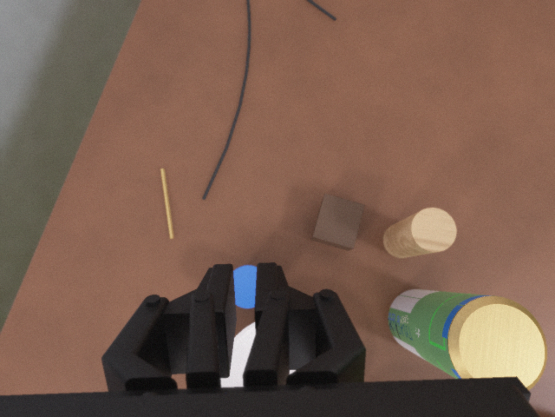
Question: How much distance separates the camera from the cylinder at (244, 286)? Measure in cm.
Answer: Approximately 29.4 centimeters.

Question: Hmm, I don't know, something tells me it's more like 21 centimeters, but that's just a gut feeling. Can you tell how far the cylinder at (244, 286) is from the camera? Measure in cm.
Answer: 29.4 centimeters, roughly.

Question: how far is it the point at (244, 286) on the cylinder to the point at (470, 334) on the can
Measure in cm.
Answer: ~15.9 centimeters

